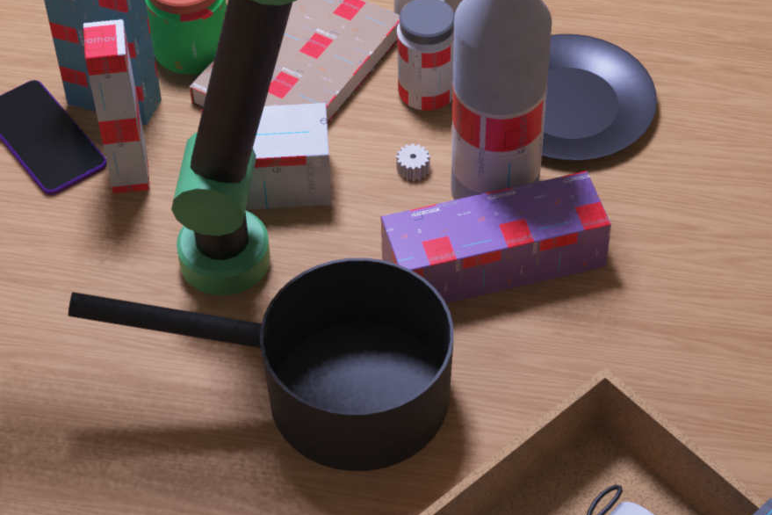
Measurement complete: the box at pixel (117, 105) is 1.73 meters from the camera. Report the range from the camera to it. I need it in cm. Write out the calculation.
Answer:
Depth = 173.0 cm (given)
There's nothing to calculate: the depth is 173.0 cm.
